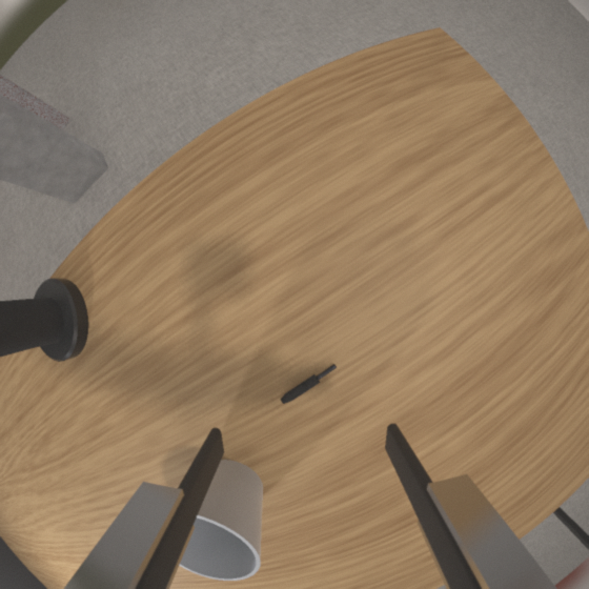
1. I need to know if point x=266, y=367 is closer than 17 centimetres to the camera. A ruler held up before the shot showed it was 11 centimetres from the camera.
Yep
